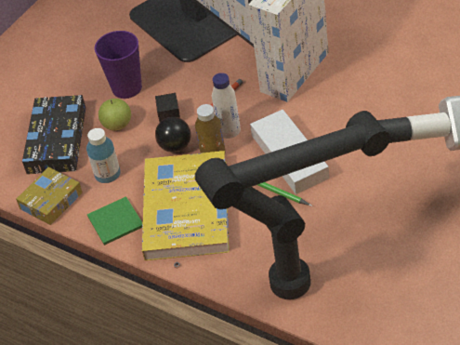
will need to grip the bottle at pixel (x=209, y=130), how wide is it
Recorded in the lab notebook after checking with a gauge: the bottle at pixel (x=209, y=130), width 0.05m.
That's given as 0.05m.
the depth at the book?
2.28m.
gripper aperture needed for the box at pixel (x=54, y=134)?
0.11m
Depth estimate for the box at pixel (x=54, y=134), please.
Depth: 2.43m.
